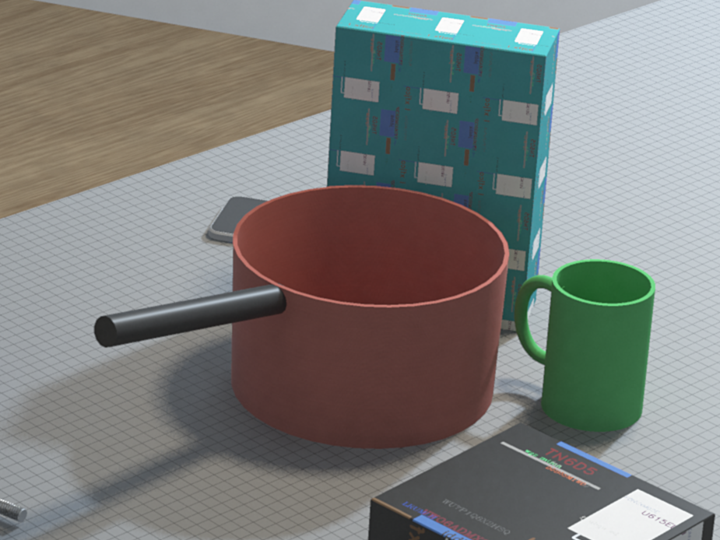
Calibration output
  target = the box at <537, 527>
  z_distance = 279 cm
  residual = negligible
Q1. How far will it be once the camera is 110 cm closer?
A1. 169 cm

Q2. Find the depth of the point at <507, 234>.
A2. Approx. 321 cm

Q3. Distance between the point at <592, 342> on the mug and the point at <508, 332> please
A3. Approx. 22 cm

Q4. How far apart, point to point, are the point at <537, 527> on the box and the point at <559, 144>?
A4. Approx. 94 cm

